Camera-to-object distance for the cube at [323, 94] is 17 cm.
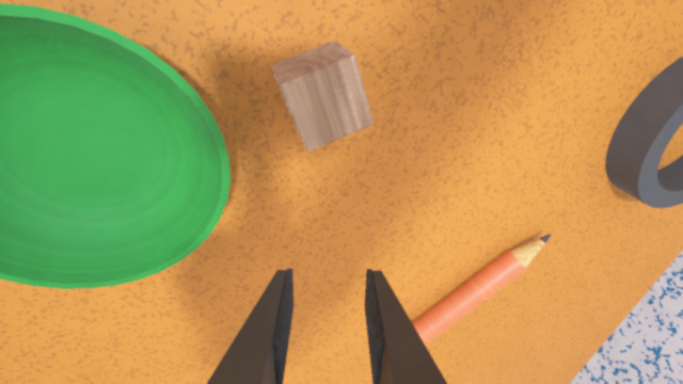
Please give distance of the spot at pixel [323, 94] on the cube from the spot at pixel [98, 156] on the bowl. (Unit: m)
0.119

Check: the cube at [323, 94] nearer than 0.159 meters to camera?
no

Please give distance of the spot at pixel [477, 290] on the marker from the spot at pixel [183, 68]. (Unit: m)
0.29

